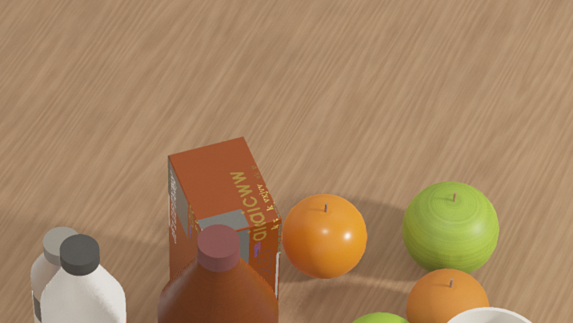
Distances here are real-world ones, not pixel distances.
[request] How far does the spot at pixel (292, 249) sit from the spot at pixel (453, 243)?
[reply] approx. 0.14 m
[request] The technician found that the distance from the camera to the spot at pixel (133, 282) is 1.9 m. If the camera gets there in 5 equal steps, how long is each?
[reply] 0.38 m
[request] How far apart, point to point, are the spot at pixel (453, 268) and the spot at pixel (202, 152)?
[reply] approx. 0.25 m
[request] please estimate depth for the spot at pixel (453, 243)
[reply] approx. 1.86 m
